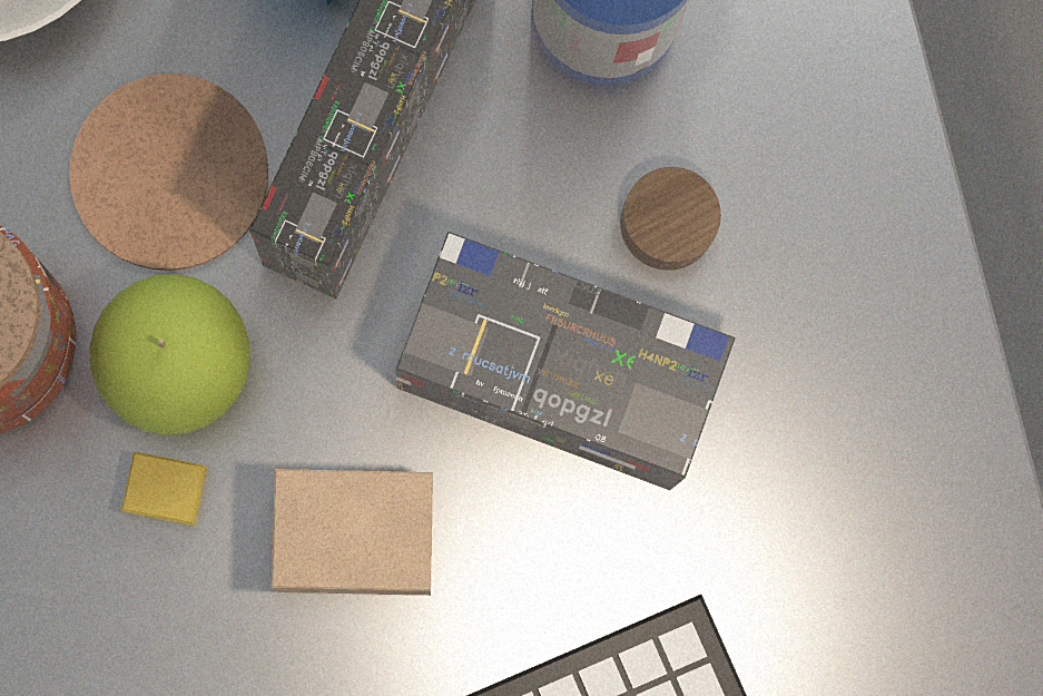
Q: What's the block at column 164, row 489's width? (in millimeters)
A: My estimate is 34 millimeters.
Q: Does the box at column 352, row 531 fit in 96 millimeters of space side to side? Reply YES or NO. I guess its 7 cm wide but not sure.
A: YES.
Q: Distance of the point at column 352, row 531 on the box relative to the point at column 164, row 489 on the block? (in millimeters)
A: ~95 millimeters
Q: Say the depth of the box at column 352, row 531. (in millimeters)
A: Roughly 1126 millimeters.
